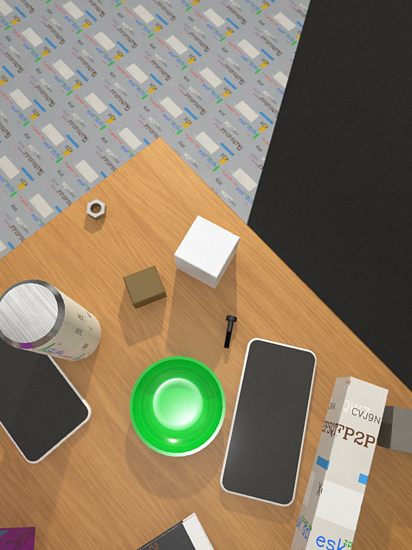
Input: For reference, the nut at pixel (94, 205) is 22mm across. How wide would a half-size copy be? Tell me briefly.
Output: That comes to 11mm.
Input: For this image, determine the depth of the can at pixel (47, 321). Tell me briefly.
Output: It's 333mm away.
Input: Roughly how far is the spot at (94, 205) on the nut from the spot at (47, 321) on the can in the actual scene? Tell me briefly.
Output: It comes to 207mm.
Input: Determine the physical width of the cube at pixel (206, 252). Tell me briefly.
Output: 54mm
